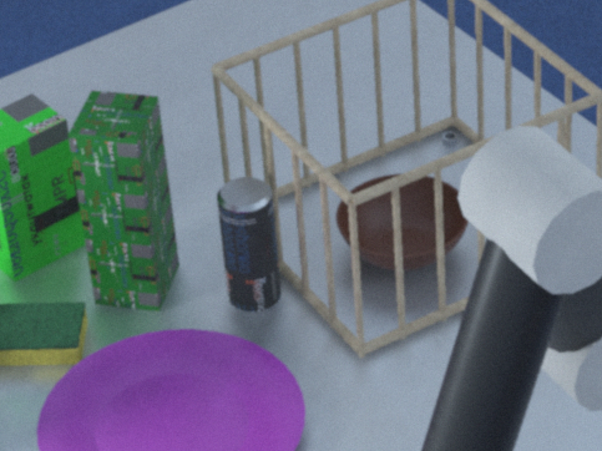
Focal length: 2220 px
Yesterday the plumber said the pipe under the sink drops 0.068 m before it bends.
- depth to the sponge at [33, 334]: 2.1 m
